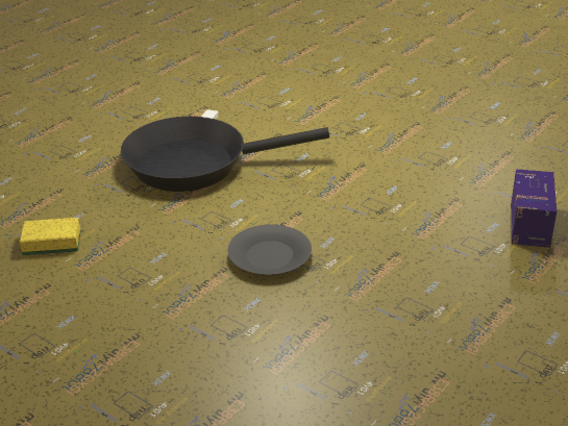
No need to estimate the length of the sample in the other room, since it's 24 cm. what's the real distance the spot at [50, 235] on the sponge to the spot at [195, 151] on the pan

About 39 cm apart.

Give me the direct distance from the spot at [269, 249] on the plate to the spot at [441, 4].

Approximately 118 cm.

